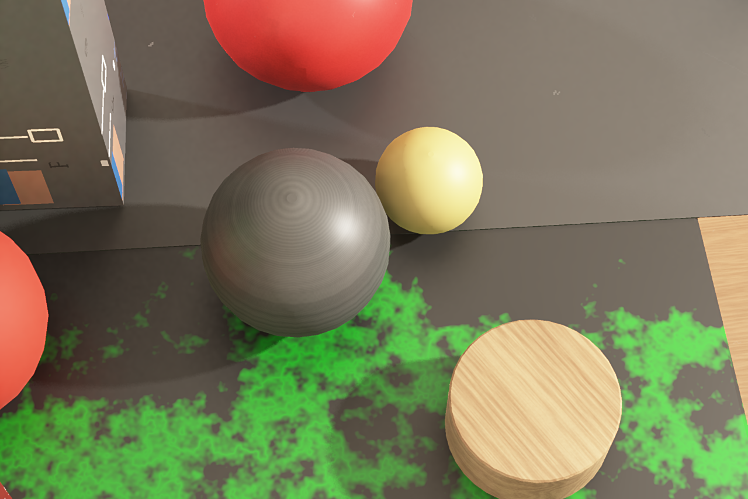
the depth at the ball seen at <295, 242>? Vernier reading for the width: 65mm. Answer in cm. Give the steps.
Physical size = 6.5 cm (as stated)
Endpoints: (228, 175), (362, 308)
Size in the image = sqrt((362 - 228)^2 + (308 - 175)^2) = 189 px
Focal length: about 1510 px
Depth = focal length * physical size / size in the image = 1510 * 6.5 / 189 = 51.9 cm
